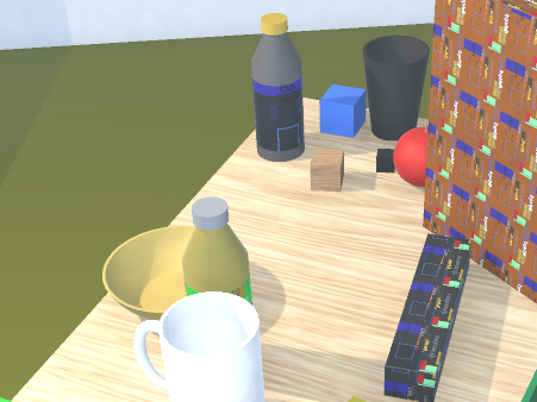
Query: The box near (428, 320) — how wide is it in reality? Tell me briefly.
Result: roughly 0.05 m
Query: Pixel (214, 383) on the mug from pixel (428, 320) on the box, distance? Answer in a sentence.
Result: The distance is about 0.23 m.
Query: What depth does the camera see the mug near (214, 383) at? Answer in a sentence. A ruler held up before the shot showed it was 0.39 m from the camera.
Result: That's 0.39 m.
